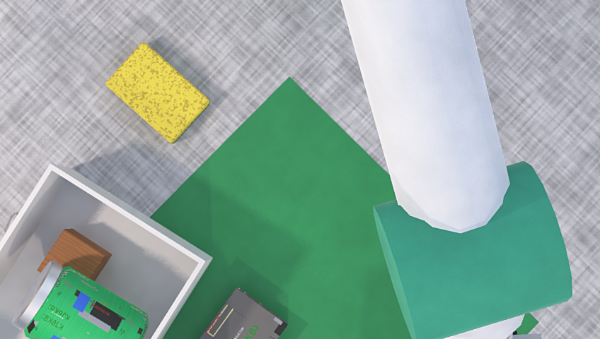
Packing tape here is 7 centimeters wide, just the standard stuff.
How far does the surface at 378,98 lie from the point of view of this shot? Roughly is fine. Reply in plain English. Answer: The distance from the camera to the surface at 378,98 is 85 centimeters.
